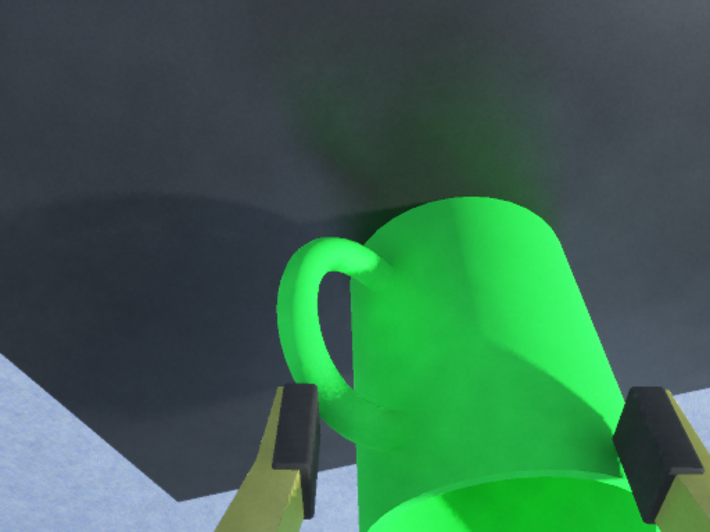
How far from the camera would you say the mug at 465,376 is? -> Approx. 155 millimetres.
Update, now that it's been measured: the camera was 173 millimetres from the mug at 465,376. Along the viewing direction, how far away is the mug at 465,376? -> 173 millimetres.
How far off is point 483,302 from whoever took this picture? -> Approx. 191 millimetres.
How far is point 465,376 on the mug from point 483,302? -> Approx. 27 millimetres.
